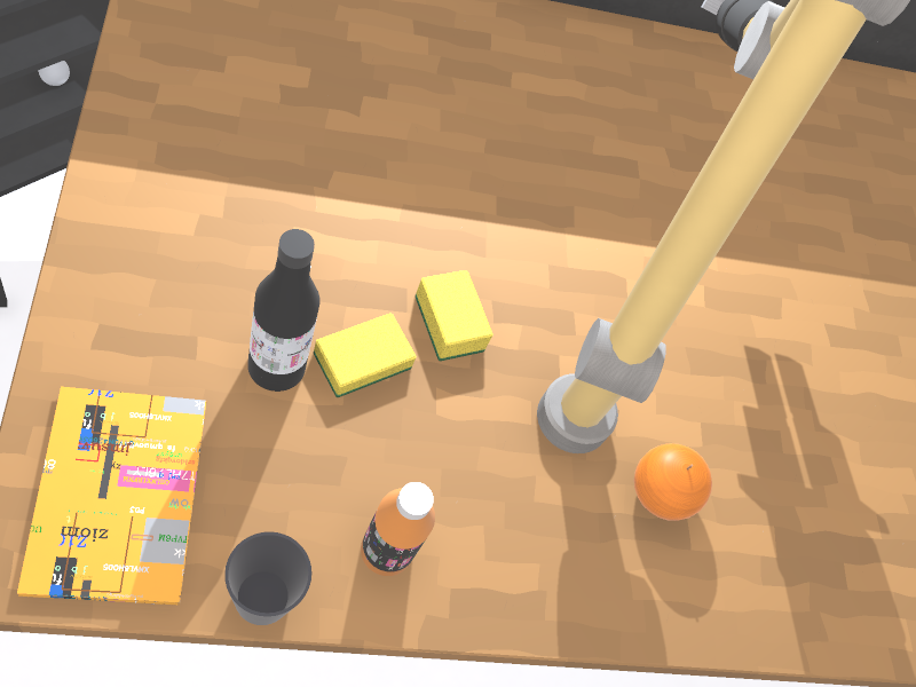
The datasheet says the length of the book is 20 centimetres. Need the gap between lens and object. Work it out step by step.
True span = 20.0 cm (as stated)
Endpoints: (98, 600), (125, 393)
Span in pixels = sqrt((125 - 98)^2 + (600 - 393)^2) = 209 px
Focal length: about 1010 px
Distance from the camera = focal length * true span / span in pixels = 1010 * 20.0 / 209 = 96.7 cm
